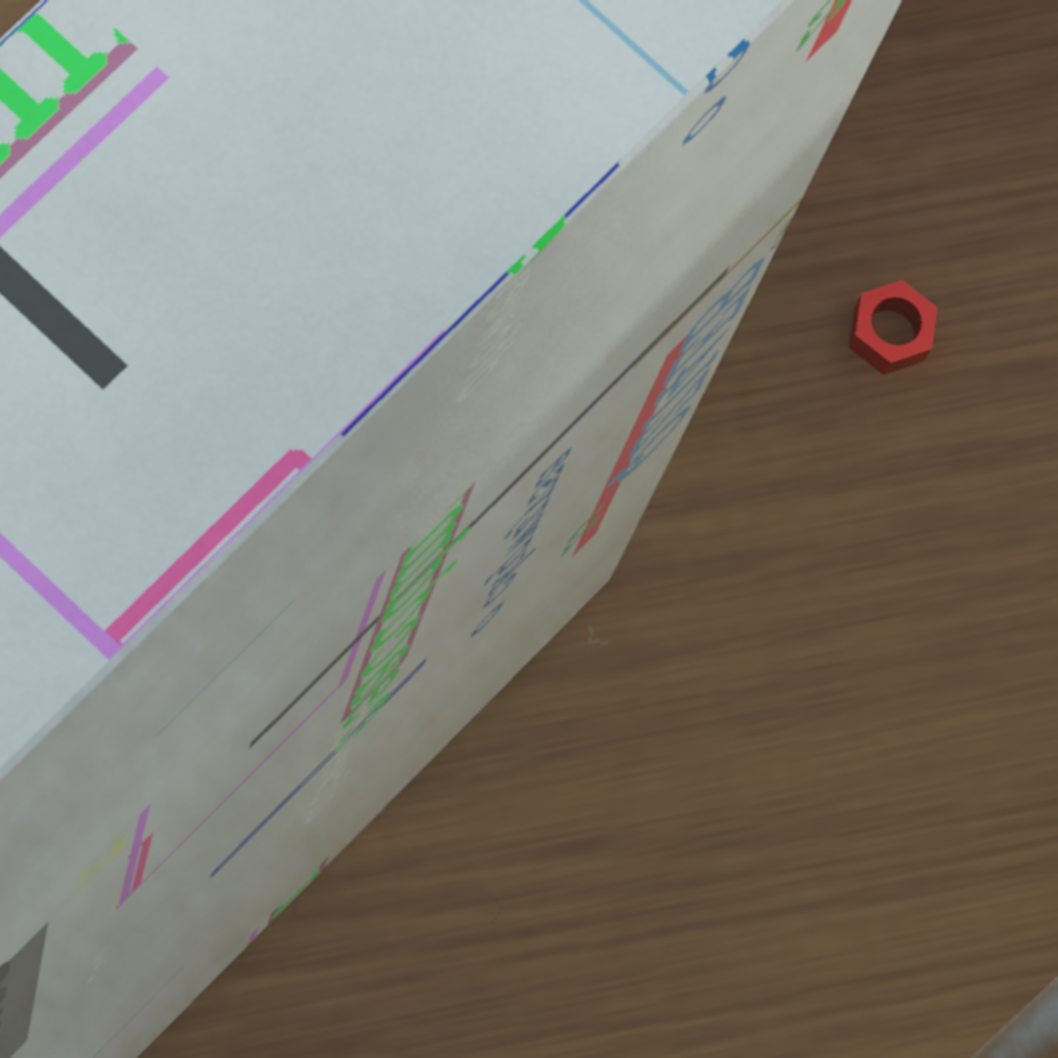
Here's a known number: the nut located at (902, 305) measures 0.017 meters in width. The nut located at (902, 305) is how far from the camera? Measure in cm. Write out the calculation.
Actual size ≈ 1.7 cm, as given
Endpoints: (853, 322), (931, 332)
Apparent size = sqrt((931 - 853)^2 + (332 - 322)^2) = 79 px
Focal length ≈ 5160 px
Distance = focal length * actual size / apparent size = 5160 * 1.7 / 79 = 111.0 cm
